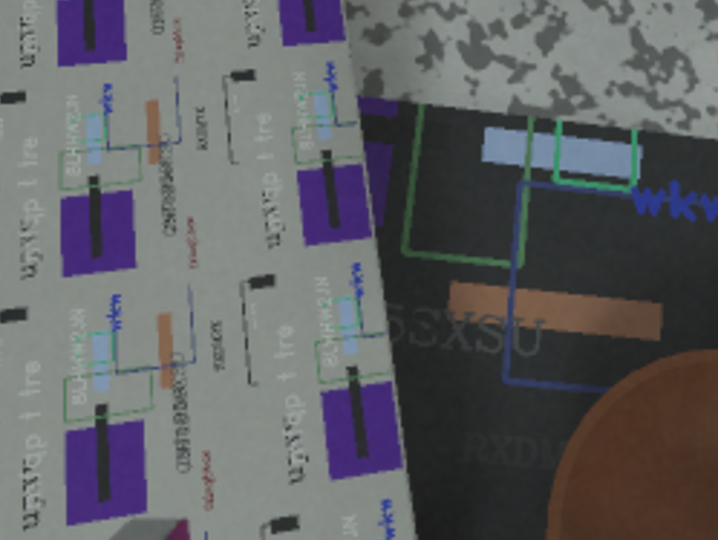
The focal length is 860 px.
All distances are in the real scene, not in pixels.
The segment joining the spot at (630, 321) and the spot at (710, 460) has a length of 42mm.
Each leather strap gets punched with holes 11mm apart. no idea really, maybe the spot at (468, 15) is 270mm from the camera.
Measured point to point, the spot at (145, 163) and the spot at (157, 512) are 77mm apart.
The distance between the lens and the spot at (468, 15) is 260mm.
